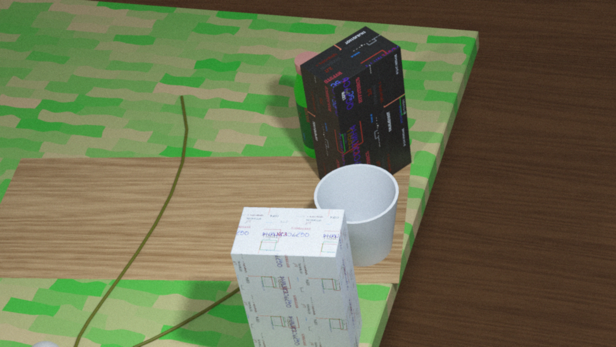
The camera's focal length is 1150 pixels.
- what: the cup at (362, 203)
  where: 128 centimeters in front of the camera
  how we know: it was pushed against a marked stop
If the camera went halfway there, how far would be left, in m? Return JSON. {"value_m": 0.64}
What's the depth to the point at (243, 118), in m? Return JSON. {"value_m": 1.468}
